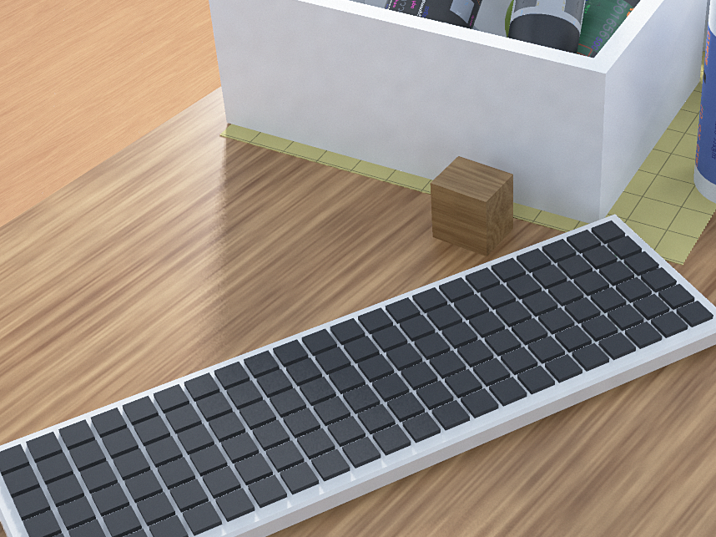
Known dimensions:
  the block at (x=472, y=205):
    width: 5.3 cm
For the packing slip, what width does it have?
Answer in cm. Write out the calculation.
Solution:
Real size = 5.3 cm (as stated)
There's nothing to calculate: the width is 5.3 cm.
